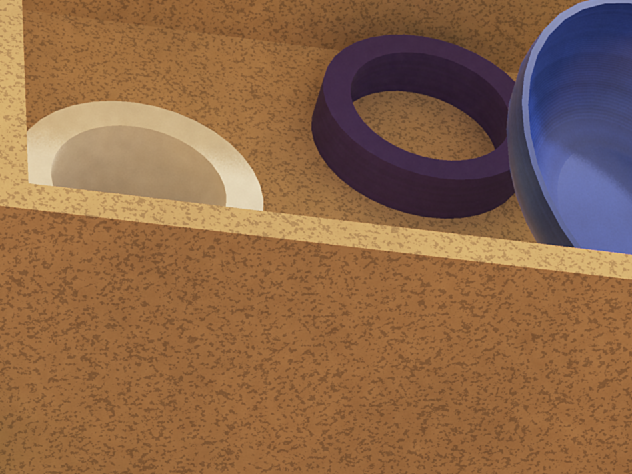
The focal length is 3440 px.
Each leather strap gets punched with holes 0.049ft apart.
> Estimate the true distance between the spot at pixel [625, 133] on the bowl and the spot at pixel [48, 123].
0.8ft
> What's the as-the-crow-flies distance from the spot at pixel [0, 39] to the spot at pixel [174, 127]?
0.9ft
